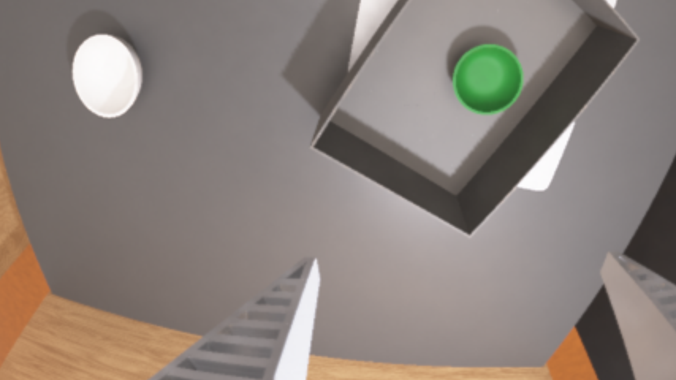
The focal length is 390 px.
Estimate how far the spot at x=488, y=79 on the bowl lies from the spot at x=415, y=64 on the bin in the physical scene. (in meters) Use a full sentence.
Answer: From the spot at x=415, y=64 on the bin to the spot at x=488, y=79 on the bowl it is 0.081 meters.
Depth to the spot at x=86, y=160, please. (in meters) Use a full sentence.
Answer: In camera coordinates, the spot at x=86, y=160 has a depth of 0.485 meters.
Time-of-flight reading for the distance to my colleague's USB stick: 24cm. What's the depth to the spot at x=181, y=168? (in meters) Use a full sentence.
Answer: Measured from the camera, the spot at x=181, y=168 is 0.481 meters away.
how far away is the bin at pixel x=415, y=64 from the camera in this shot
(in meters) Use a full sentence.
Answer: The range from the camera to the bin at pixel x=415, y=64 is 0.389 meters.
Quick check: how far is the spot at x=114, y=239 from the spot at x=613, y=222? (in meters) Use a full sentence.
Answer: Measured point to point, the spot at x=114, y=239 and the spot at x=613, y=222 are 0.773 meters apart.
